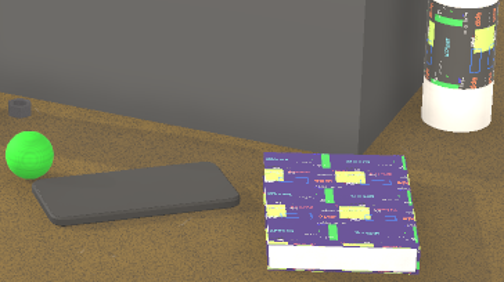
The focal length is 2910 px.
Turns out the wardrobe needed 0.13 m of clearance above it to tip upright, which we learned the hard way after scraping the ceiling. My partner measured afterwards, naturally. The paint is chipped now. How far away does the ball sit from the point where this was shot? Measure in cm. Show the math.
True span: about 3.9 cm
Endpoints: (13, 172), (46, 138)
Span in pixels = sqrt((46 - 13)^2 + (172 - 138)^2) = 47 px
Depth = focal length * true span / span in pixels = 2910 * 3.9 / 47 = 241.5 cm
